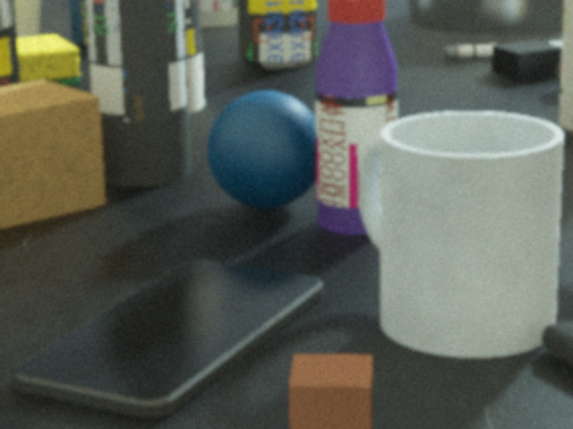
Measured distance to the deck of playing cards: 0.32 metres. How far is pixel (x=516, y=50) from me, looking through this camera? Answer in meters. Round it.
Close to 1.15 metres.
